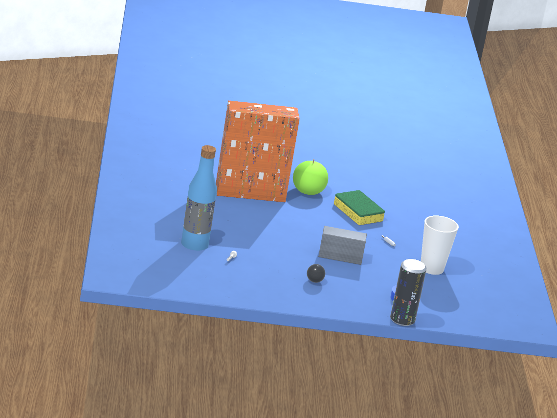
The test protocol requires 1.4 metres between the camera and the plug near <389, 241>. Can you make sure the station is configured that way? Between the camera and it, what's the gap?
4.07 metres
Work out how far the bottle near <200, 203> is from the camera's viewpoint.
3.86 metres
